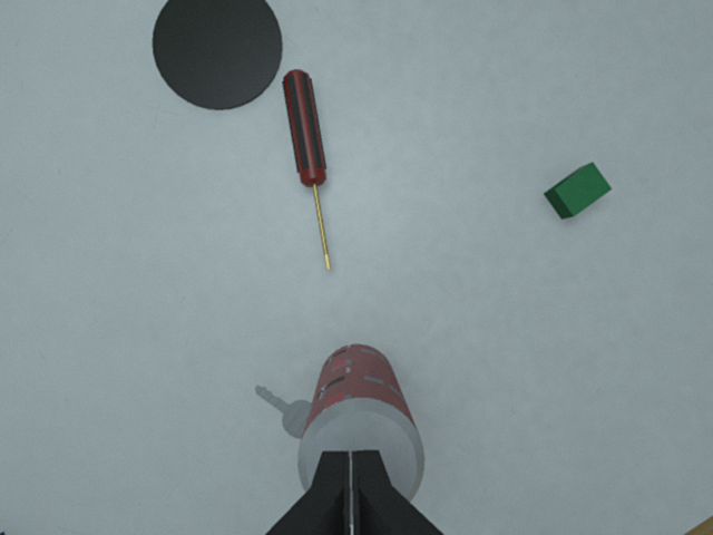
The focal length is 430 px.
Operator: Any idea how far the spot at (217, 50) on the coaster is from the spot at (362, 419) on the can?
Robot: 269 millimeters
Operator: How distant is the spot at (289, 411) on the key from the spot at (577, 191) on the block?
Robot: 251 millimeters
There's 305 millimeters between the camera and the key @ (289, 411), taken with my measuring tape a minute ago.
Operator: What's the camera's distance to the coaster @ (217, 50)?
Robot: 303 millimeters
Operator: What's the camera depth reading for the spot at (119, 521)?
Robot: 307 millimeters
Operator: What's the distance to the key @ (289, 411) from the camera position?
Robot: 305 millimeters
